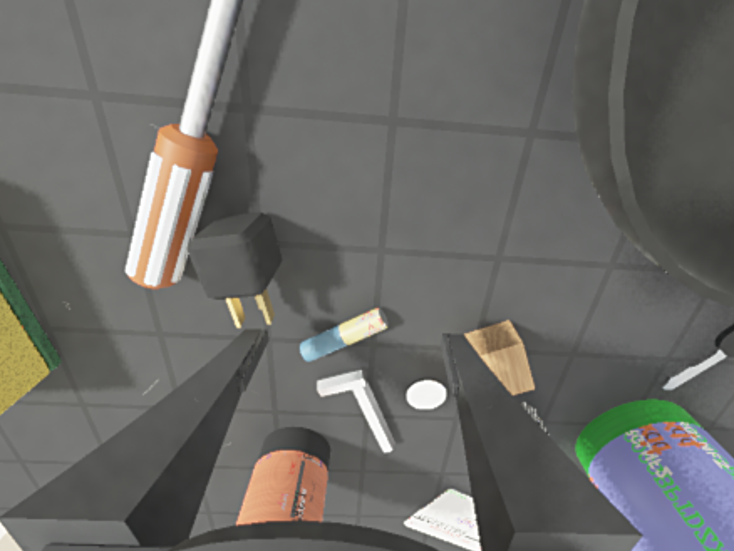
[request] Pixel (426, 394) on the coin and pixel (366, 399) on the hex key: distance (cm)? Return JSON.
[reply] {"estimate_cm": 3.4}
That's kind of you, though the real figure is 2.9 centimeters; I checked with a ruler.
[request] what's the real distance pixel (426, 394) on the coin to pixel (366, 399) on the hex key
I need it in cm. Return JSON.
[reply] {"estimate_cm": 2.9}
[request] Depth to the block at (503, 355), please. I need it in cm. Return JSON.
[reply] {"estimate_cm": 12.9}
